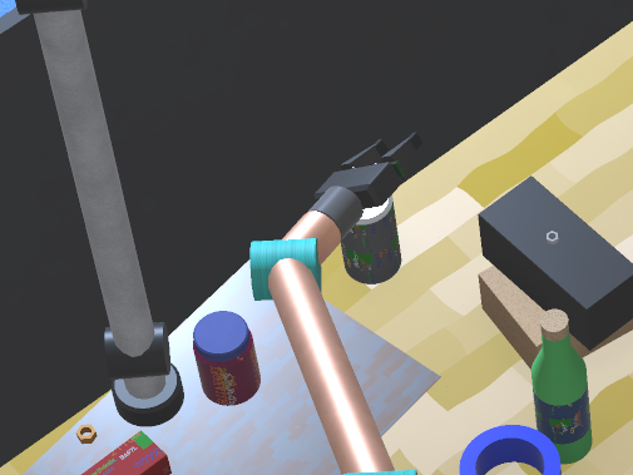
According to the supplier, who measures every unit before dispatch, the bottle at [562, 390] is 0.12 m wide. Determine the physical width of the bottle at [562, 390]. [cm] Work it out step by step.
Actual size ≈ 12.0 cm (your figure)
No estimate is needed, so the answer is 12.0 cm.
